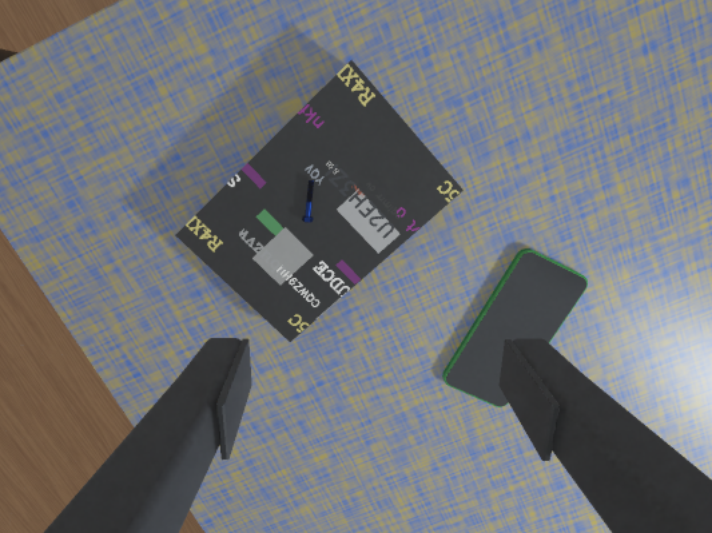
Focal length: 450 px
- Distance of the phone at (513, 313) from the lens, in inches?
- 17.1 inches, roughly.
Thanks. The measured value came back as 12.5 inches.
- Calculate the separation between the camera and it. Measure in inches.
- The depth is 12.5 inches.
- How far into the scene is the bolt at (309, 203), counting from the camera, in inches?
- It's 10.5 inches away.
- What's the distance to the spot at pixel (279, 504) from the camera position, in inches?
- It's 14.3 inches away.
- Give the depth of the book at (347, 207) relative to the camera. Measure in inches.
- It's 10.7 inches away.
